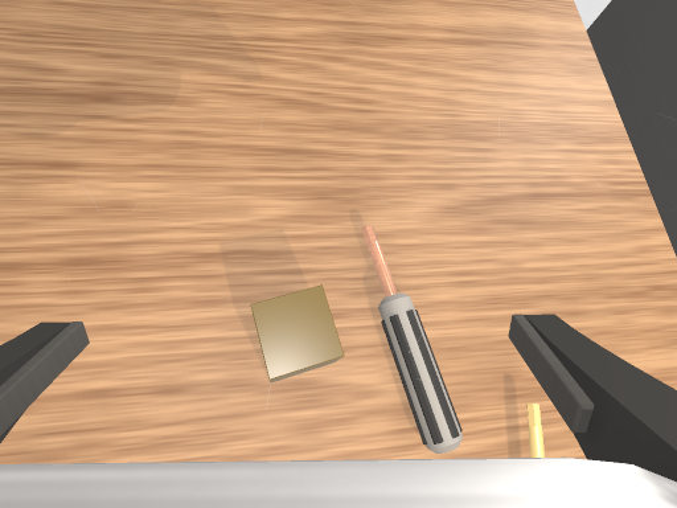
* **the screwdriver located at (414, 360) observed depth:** 0.18m
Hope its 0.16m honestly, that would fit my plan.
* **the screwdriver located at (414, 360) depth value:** 0.18m
